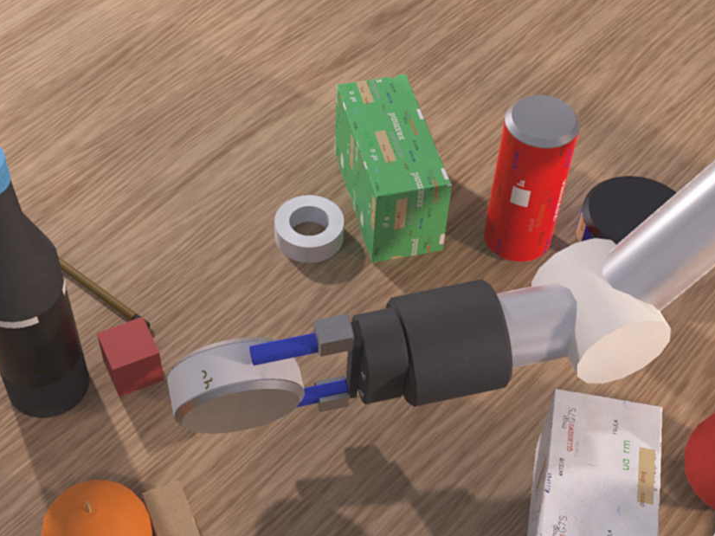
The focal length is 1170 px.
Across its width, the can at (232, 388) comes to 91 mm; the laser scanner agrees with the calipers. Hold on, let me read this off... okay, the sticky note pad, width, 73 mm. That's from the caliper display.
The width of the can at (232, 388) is 91 mm.
